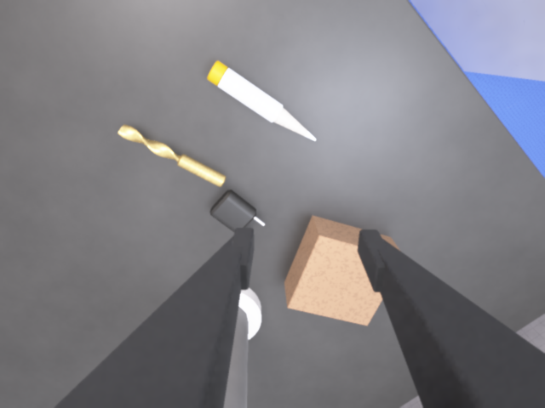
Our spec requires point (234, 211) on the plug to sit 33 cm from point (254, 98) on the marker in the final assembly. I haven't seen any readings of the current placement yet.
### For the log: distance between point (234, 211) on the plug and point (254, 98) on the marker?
Approximately 11.4 cm

